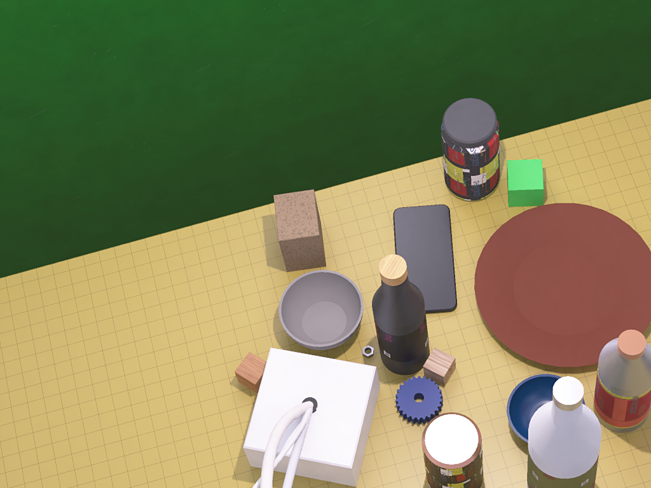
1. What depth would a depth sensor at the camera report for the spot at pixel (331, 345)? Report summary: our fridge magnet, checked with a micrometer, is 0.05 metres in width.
1.91 metres
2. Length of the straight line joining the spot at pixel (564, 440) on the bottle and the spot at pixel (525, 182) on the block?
0.45 metres
